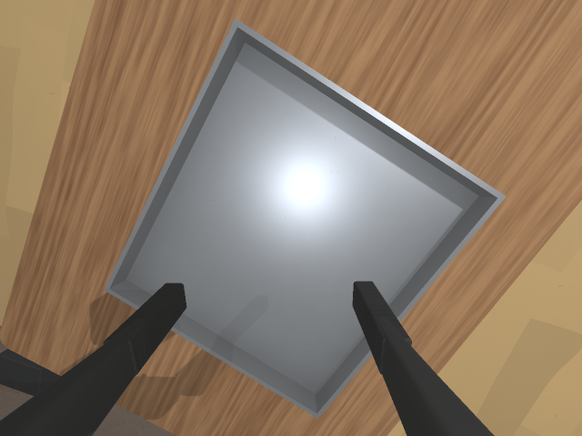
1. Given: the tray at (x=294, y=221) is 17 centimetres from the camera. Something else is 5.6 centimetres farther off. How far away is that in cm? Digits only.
22.6
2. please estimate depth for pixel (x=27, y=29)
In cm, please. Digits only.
16.2
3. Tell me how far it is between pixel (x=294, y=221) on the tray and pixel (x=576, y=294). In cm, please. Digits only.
20.8
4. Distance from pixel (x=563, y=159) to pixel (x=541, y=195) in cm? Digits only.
2.5
